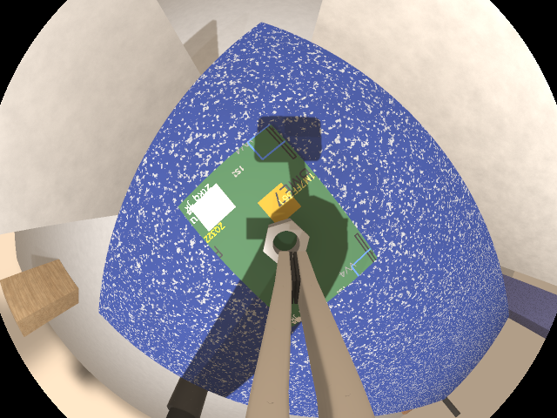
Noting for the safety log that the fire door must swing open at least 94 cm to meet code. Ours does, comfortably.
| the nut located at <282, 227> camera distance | 16.4 cm. |
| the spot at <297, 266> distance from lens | 9.3 cm. |
